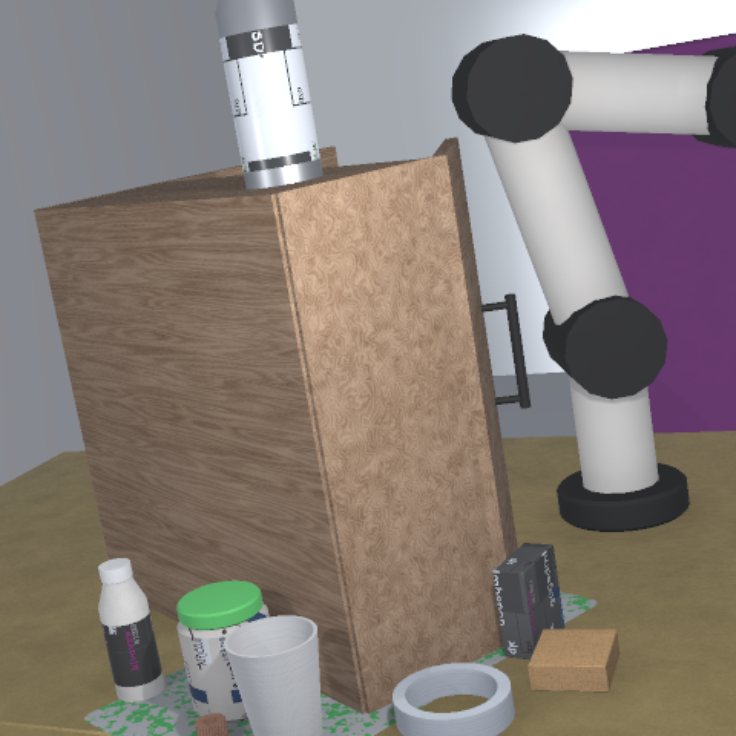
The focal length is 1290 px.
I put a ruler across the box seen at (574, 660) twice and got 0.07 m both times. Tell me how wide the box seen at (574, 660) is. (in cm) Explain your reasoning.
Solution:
True size ≈ 7.0 cm (your figure)
So the width is 7.0 cm.
